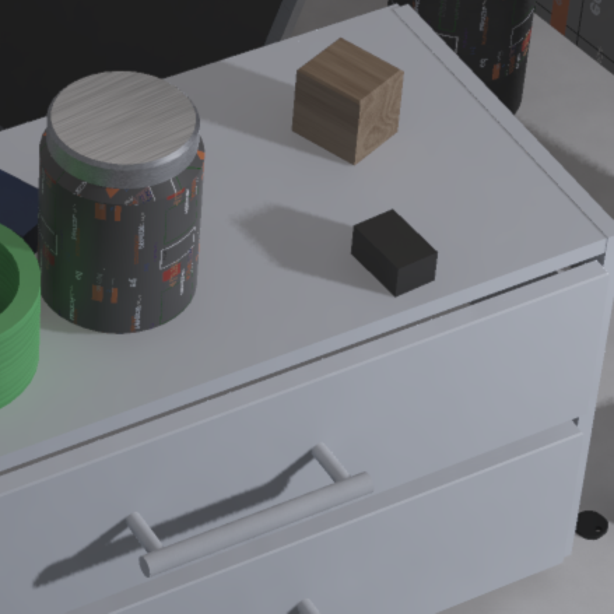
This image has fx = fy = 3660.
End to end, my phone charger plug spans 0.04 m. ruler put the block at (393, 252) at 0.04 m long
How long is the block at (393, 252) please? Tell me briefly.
It's 0.04 m long.

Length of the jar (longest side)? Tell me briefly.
It's 0.12 m long.

